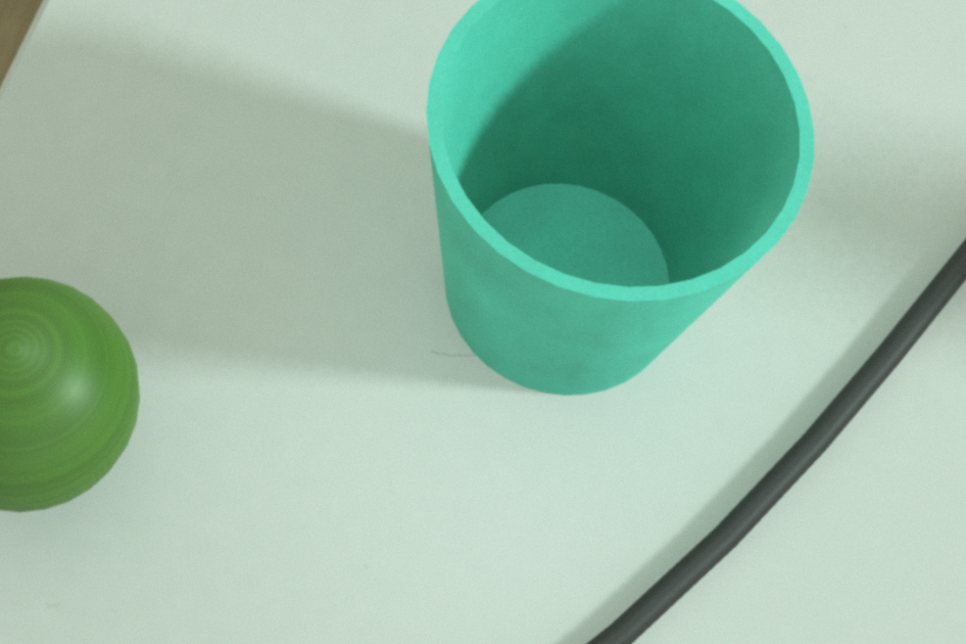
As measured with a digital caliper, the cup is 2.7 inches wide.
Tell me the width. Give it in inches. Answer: 2.7 inches
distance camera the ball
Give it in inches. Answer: roughly 12.5 inches
